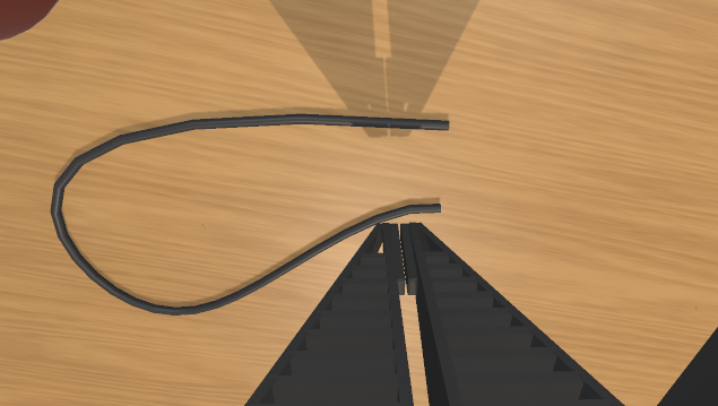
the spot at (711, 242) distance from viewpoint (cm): 17
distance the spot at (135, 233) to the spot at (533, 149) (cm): 15
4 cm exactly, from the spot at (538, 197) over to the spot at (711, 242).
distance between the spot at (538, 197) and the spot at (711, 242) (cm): 4
